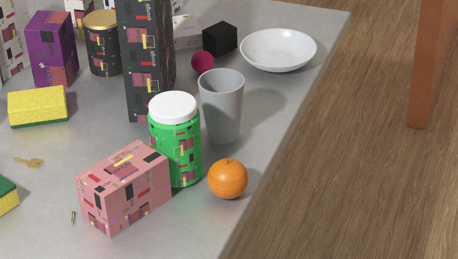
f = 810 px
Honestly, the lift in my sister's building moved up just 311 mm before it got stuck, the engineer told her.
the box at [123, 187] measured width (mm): 101
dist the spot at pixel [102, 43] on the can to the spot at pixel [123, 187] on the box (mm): 405
